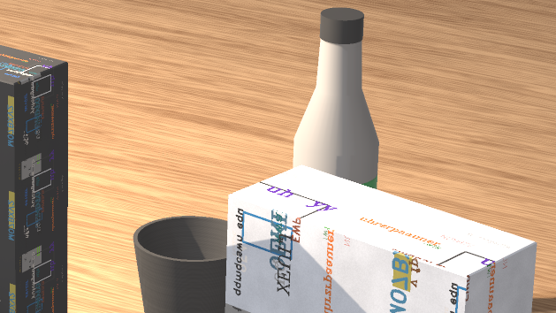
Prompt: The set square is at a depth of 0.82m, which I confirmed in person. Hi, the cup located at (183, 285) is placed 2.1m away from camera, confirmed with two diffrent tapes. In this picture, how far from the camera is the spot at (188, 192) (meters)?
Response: ~2.5m.

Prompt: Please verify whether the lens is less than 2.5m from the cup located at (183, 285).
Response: Yes.

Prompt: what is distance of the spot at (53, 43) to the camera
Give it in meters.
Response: ~2.9m.

